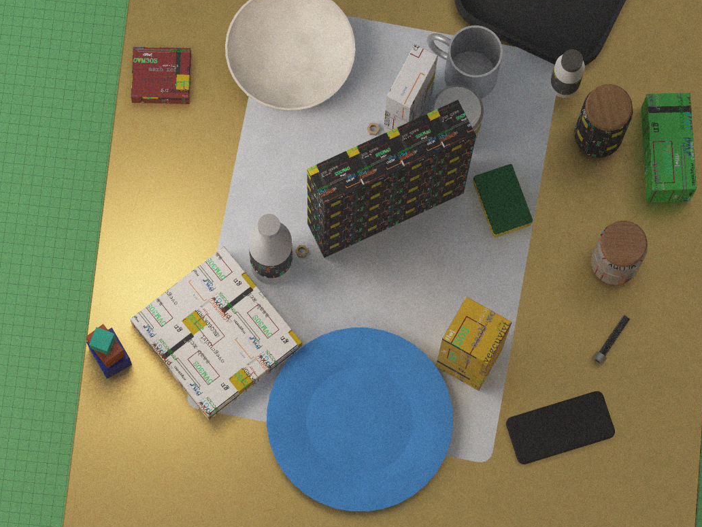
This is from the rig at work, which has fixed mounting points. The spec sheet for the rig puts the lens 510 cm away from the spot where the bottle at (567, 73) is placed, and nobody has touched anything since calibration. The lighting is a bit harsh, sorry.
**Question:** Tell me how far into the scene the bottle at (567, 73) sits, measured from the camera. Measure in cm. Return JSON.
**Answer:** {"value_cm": 510}

